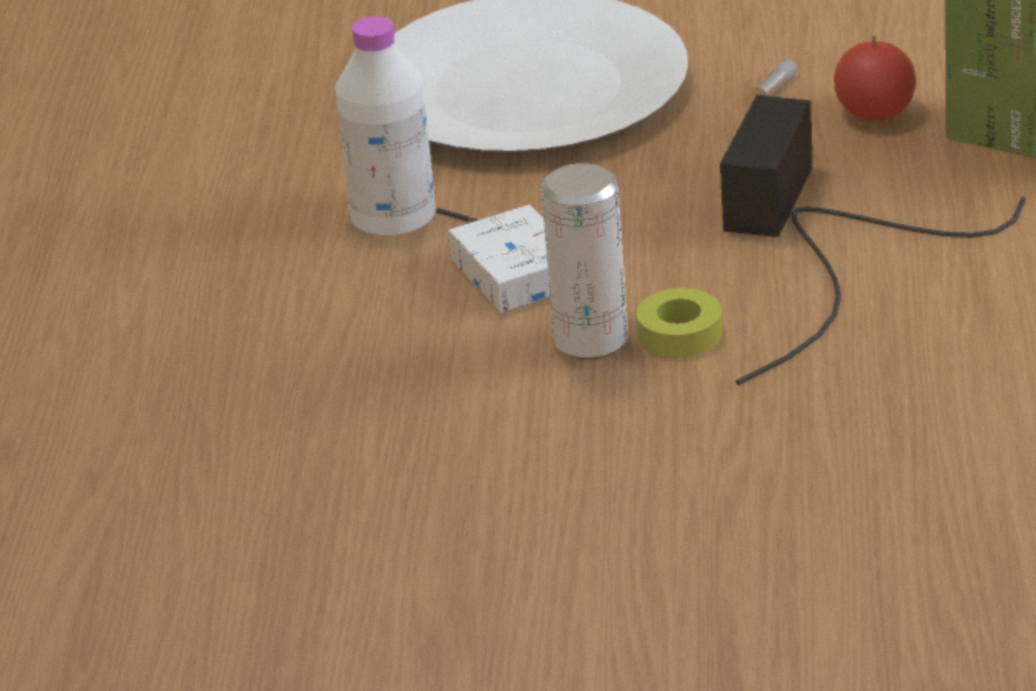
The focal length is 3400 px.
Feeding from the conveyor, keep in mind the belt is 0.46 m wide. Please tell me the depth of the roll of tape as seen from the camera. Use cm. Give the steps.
Real size ~ 5.9 cm
Opposite edges: (637, 323), (720, 323)
Apparent size = 720 - 637 = 83 px
Distance = focal length * real size / apparent size = 3400 * 5.9 / 83 = 241.7 cm
